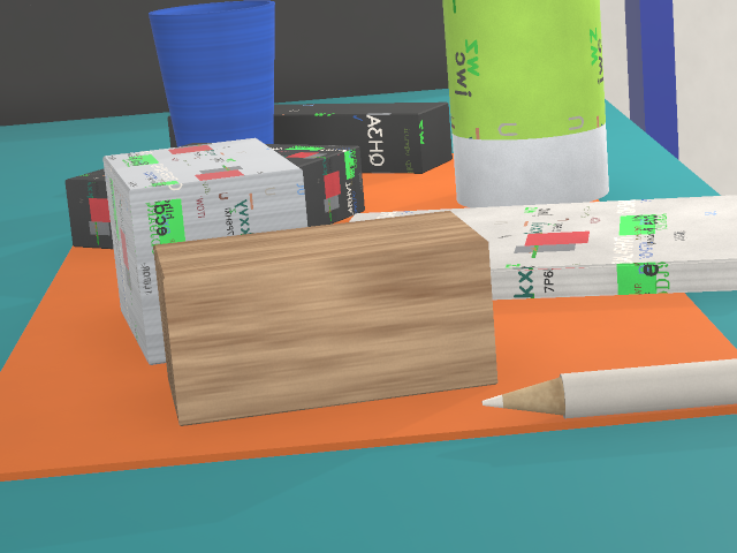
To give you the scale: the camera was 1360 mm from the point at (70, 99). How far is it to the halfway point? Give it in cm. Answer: 68 centimetres
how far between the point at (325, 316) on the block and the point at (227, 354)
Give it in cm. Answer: 3.5 centimetres
